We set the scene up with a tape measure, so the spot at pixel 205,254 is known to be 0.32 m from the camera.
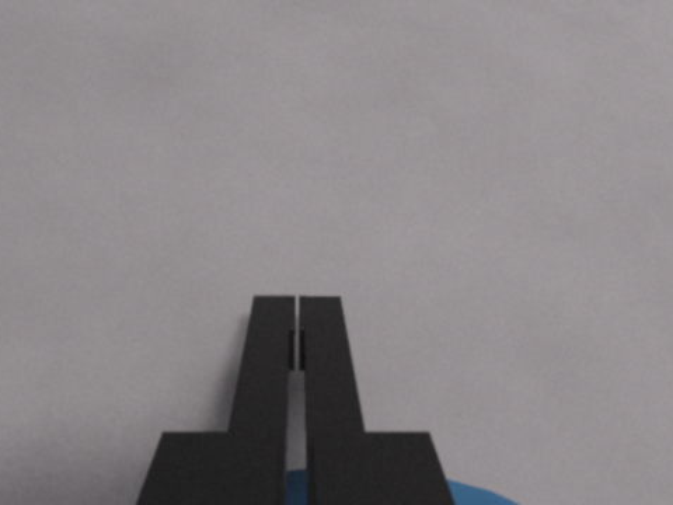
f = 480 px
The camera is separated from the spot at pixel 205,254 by 0.32 m.
